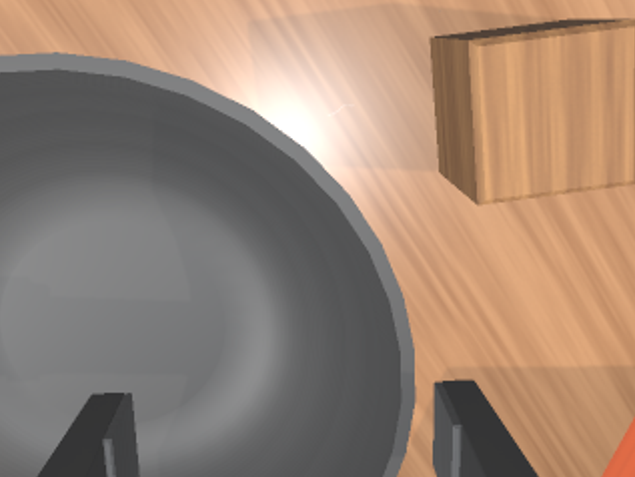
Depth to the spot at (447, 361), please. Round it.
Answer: ~19 cm
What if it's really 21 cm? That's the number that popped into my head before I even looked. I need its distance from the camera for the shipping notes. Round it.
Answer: ~19 cm
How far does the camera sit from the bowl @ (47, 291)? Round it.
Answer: ~17 cm
